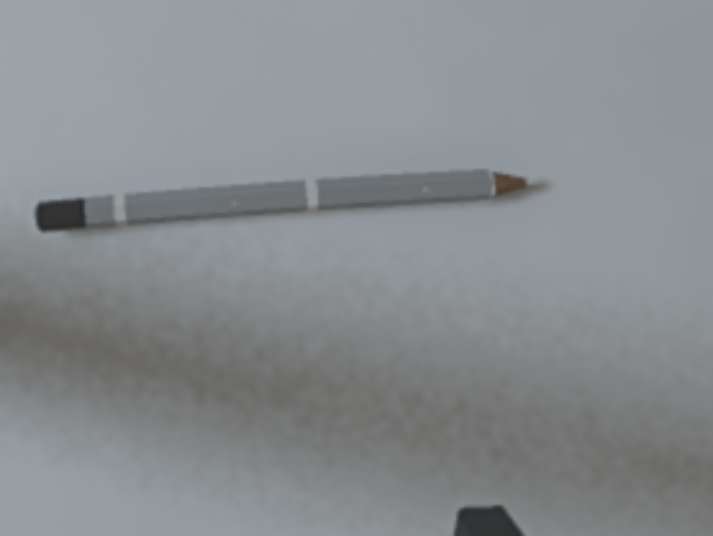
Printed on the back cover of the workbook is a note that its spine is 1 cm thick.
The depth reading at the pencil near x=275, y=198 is 23 cm.
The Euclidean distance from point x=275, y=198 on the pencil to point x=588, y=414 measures 13 cm.
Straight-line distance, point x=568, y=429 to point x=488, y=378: 4 cm.
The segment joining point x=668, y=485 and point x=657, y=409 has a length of 3 cm.
